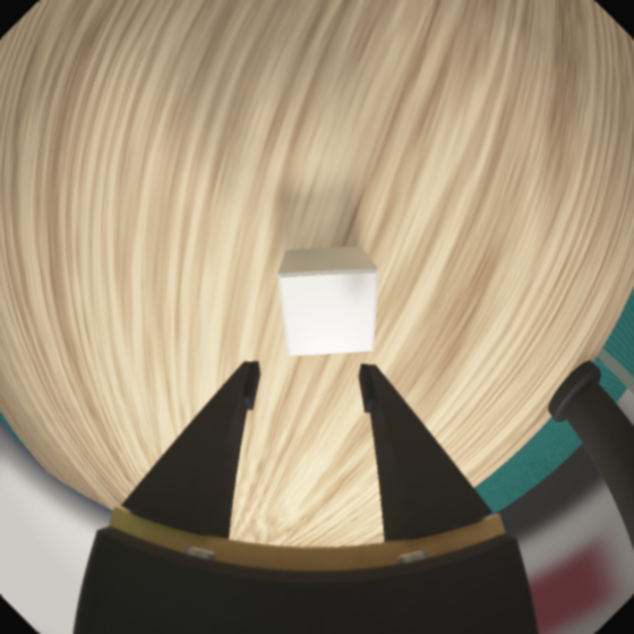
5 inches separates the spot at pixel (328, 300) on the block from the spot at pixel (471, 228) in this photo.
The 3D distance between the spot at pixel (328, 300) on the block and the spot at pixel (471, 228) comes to 5 inches.
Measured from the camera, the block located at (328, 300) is 5 inches away.
